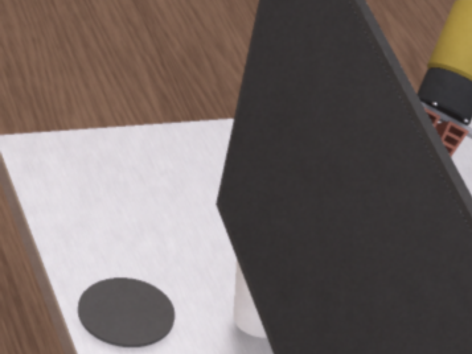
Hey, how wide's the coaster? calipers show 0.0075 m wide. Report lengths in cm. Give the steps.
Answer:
0.0075 m can't be right, so I'll go by the picture.
Distance from the camera ≈ 166.7 cm
Opposite edges: (78, 312), (175, 312)
Apparent size = 175 - 78 = 97 px
Focal length ≈ 1720 px
True size = distance from the camera × apparent size / focal length = 166.7 × 97 / 1720 = 9.4 cm
